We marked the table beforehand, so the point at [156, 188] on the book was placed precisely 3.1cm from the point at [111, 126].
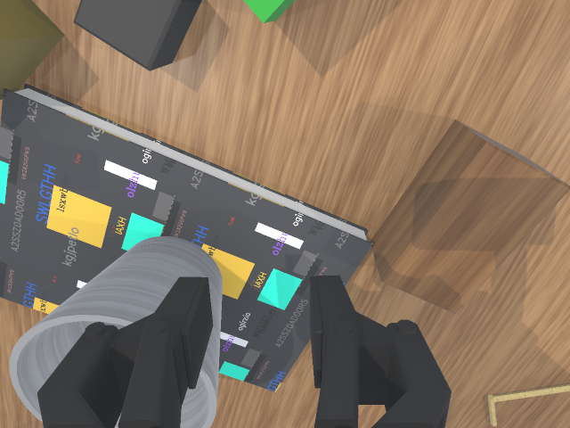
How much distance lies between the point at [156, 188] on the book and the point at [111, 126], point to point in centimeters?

3.1

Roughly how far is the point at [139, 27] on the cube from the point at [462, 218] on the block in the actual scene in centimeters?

12.4

